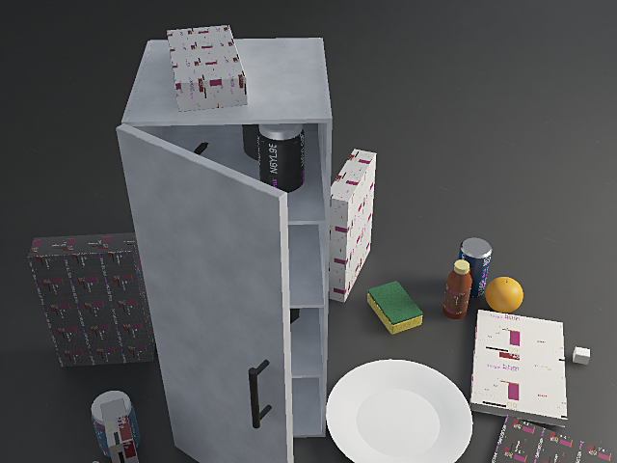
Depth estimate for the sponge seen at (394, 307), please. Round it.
154 cm

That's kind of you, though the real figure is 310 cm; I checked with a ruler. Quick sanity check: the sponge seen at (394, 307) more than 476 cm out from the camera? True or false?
false

